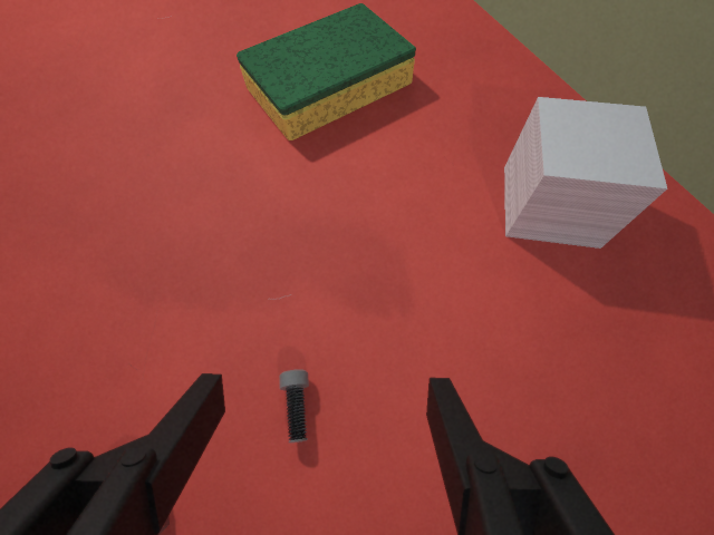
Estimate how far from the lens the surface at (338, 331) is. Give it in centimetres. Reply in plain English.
Maybe 17.6 cm.

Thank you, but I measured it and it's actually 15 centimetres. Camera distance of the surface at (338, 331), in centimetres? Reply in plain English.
The camera is 15 cm from the surface at (338, 331).

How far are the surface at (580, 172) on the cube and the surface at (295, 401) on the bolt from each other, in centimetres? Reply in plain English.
12.9 cm

